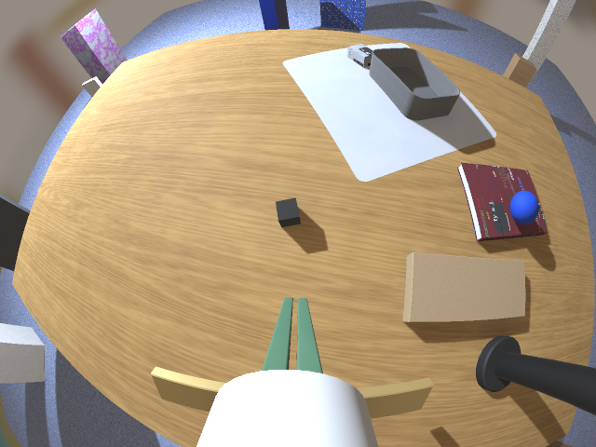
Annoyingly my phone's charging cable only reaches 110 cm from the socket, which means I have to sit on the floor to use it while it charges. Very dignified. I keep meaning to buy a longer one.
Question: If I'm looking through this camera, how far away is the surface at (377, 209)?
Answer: Around 32.9 cm.

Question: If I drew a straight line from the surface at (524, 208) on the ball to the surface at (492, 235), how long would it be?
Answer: Around 7.4 cm.

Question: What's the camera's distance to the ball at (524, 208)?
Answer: Around 24.3 cm.

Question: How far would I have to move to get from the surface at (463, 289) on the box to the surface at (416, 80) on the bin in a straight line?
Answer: Around 45.6 cm.

